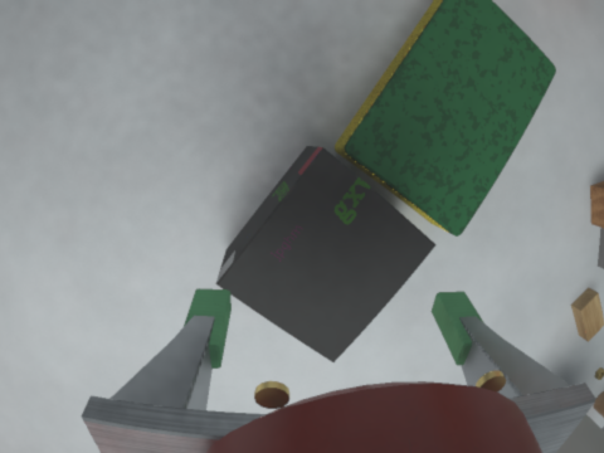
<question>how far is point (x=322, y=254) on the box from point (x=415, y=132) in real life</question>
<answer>approx. 6.7 cm</answer>
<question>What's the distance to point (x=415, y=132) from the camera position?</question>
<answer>approx. 15.8 cm</answer>
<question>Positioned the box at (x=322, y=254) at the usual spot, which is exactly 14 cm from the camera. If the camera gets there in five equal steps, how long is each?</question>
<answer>2.8 cm</answer>
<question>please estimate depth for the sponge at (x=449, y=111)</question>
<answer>approx. 15.3 cm</answer>
